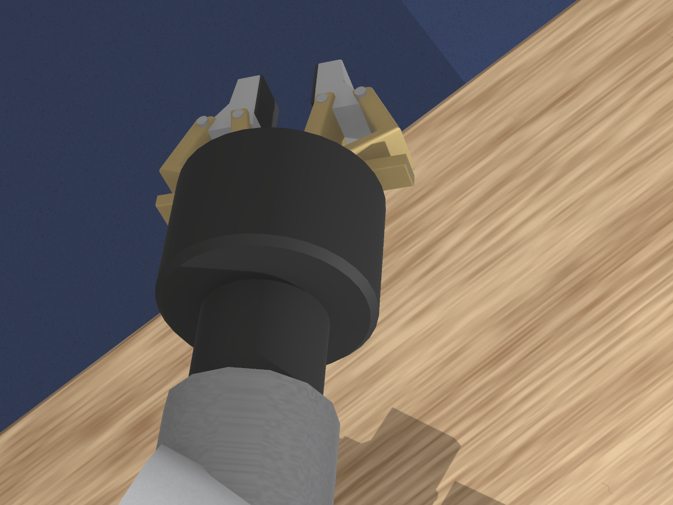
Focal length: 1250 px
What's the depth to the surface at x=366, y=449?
about 33.6 in
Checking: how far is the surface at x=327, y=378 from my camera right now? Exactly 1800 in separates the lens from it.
Roughly 33.7 in. The 1800 in figure must have the wrong number or unit.
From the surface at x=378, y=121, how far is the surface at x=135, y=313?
about 45.9 in
